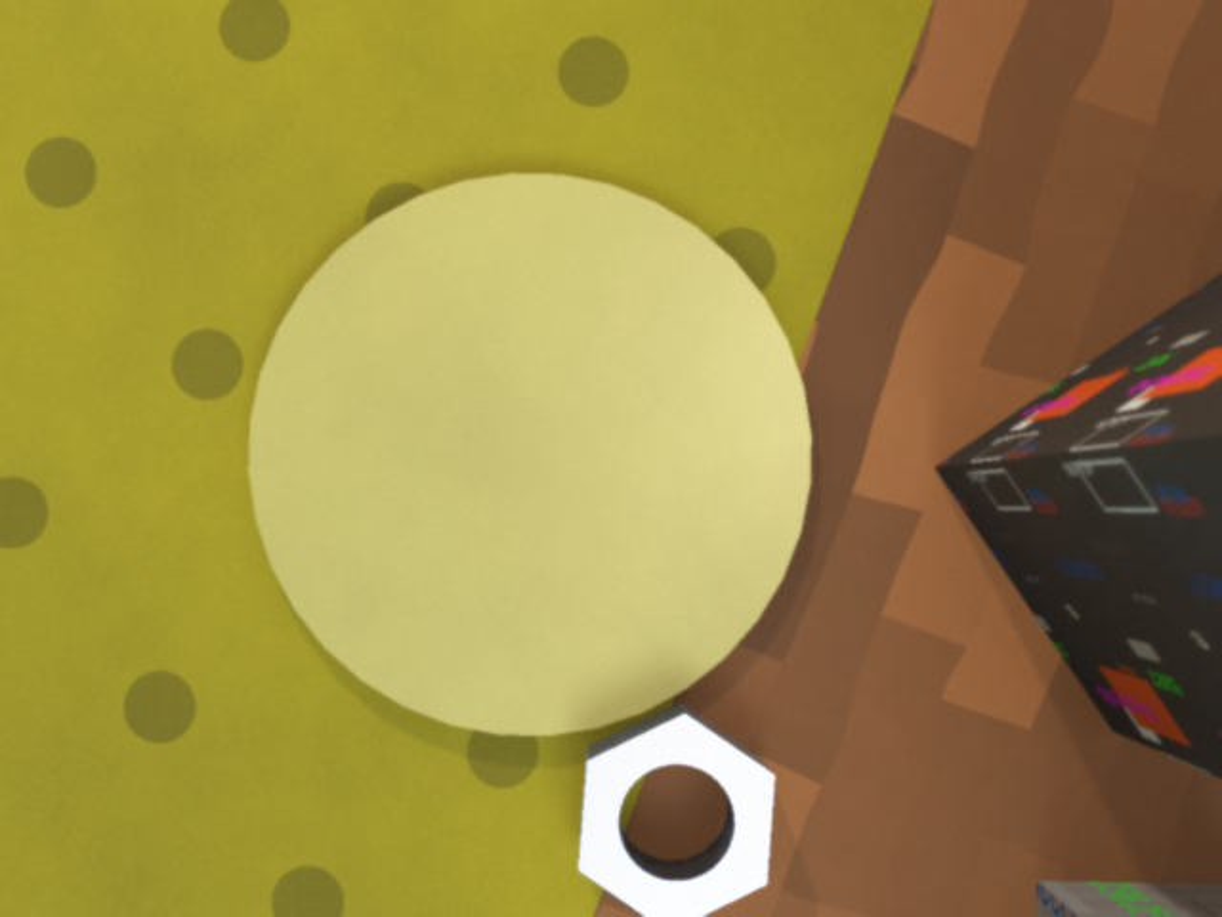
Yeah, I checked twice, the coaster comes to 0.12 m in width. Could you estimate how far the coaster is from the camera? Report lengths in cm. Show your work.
Physical size = 12.0 cm (from the question)
Opposite edges: (249, 454), (810, 454)
Size in pixels = 810 − 249 = 561 px
Focal length ≈ 1620 px
Distance = focal length × physical size / size in pixels = 1620 × 12.0 / 561 = 34.7 cm
